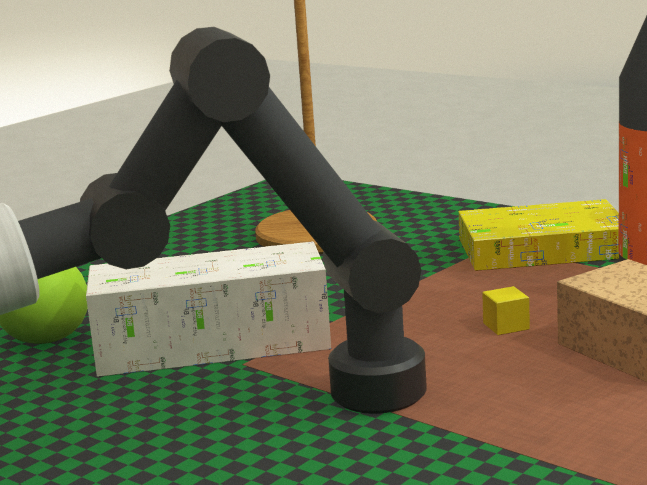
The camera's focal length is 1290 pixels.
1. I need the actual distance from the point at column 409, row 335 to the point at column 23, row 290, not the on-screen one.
Approximately 13.2 inches.
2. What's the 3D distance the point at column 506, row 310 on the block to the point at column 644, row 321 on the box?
roughly 5.4 inches
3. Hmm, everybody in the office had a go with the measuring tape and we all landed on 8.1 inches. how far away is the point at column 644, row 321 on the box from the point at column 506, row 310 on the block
That's given as 8.1 inches.
